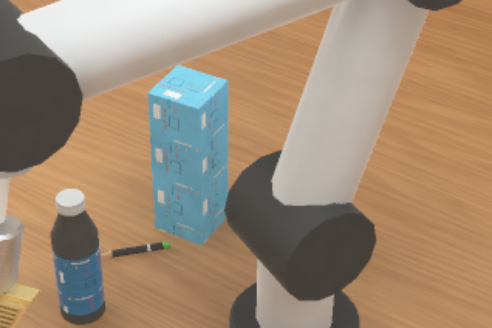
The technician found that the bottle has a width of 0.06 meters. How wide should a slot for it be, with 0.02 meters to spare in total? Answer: That comes to 0.08 meters.
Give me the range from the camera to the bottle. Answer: The depth is 1.52 meters.
